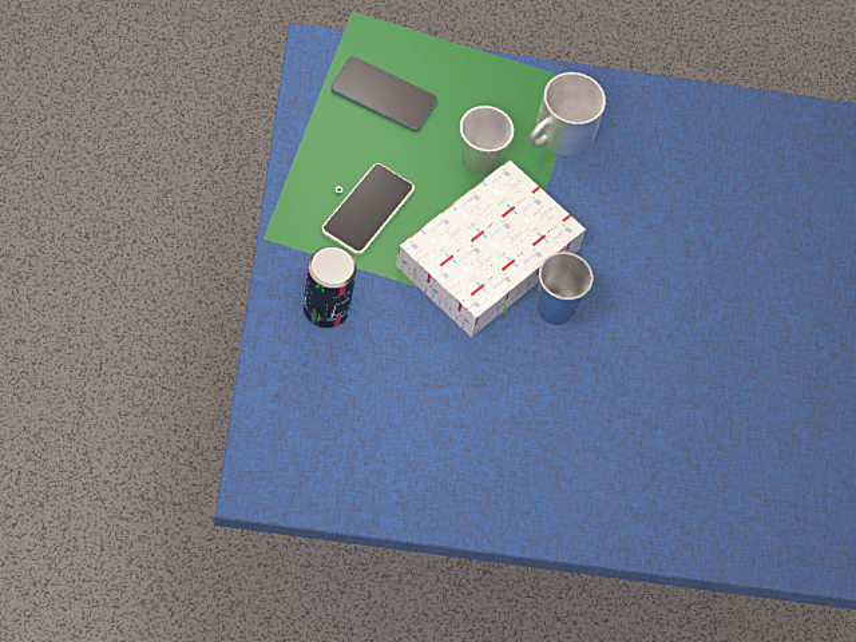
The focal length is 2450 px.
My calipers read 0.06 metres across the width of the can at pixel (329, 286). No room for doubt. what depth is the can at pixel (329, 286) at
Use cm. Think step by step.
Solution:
True span = 6.0 cm (as stated)
Opposite edges: (306, 283), (353, 291)
Span in pixels = √((353 − 306)² + (291 − 283)²) = 48 px
Distance from the camera = focal length × true span / span in pixels = 2450 × 6.0 / 48 = 306.2 cm
